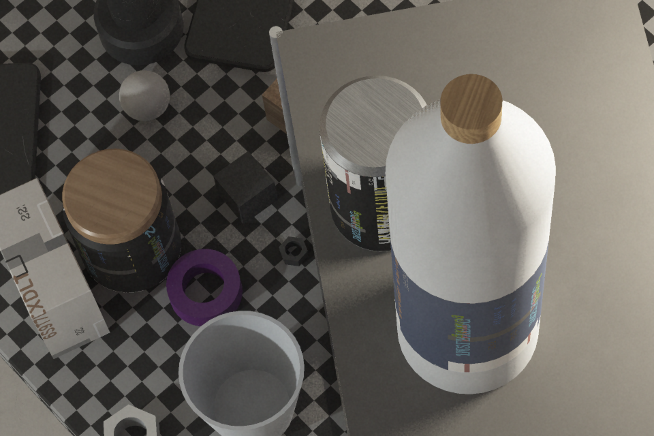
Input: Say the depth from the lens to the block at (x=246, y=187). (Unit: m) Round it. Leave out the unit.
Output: 1.5
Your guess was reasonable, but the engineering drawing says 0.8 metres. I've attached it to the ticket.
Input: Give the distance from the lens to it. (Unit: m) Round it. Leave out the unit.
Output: 0.8
